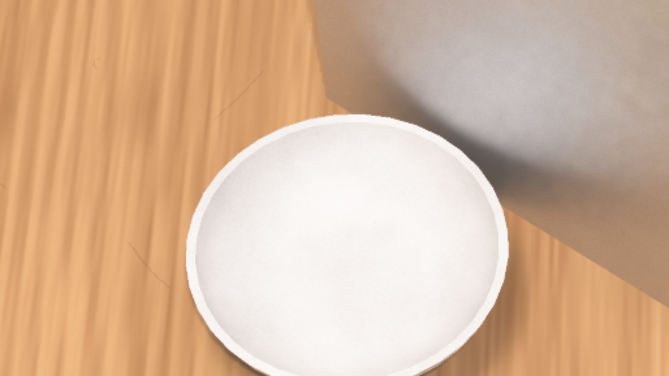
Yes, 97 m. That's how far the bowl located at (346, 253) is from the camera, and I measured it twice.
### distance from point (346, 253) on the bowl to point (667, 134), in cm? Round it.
14cm

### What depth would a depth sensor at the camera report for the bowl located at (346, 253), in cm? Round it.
That 97 m doesn't fit this picture. I'd estimate 97cm.

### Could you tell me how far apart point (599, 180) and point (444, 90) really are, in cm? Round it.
6cm

